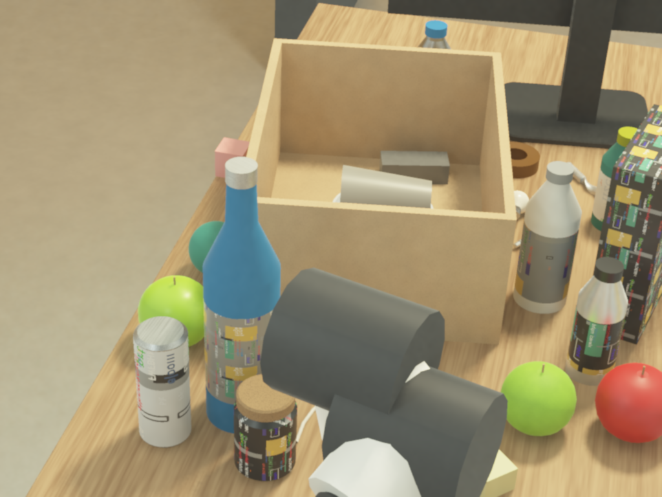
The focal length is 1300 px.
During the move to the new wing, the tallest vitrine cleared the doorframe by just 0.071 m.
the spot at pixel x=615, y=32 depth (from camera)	4 m.
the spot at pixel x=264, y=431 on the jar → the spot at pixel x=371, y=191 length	0.4 m.
